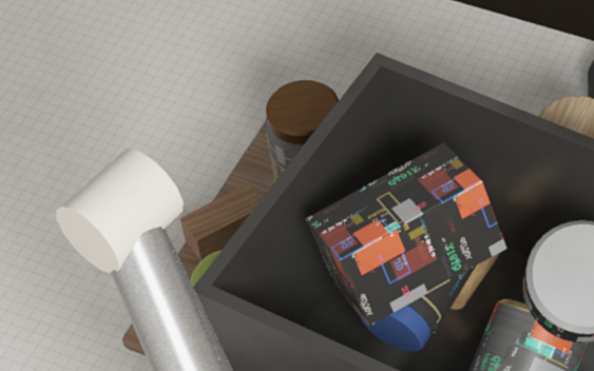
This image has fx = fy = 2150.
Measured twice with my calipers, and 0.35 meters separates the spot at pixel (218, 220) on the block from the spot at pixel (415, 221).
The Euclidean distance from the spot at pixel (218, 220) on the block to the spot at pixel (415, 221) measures 0.35 meters.
